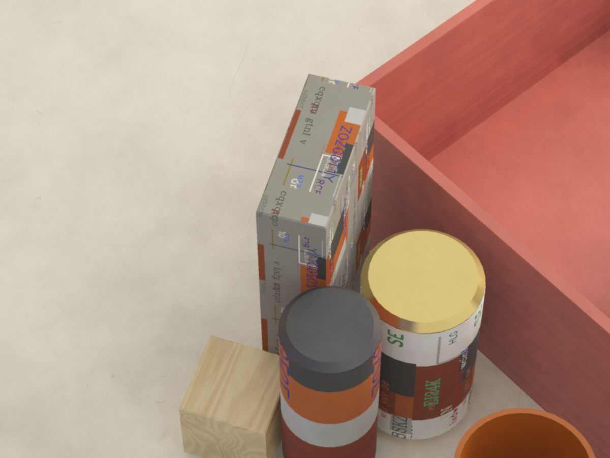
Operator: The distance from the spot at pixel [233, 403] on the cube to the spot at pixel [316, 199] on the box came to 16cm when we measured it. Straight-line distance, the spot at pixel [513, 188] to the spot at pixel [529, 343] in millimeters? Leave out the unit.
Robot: 166
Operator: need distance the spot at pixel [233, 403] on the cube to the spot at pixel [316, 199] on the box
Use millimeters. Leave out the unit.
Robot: 160
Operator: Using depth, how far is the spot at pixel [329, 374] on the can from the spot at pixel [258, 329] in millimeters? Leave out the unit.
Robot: 191
